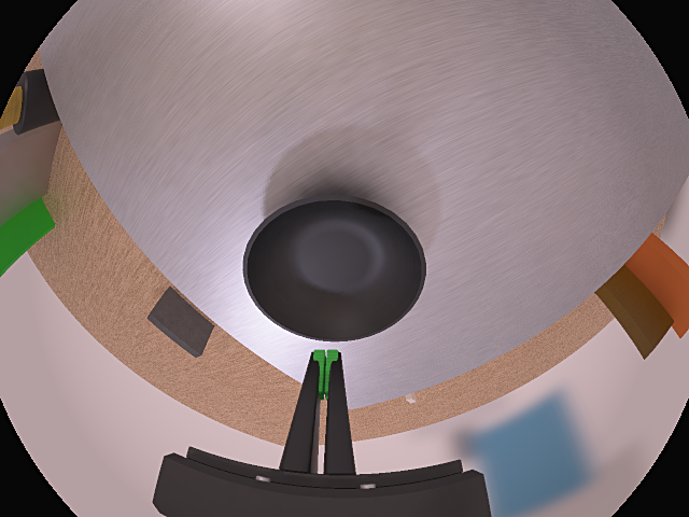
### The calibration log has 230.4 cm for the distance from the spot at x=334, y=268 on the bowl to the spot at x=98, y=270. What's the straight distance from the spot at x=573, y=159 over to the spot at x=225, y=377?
about 260.4 cm

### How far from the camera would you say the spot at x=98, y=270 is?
about 115.4 cm

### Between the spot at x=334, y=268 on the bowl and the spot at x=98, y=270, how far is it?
230.4 cm

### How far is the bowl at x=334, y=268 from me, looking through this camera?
about 16 cm

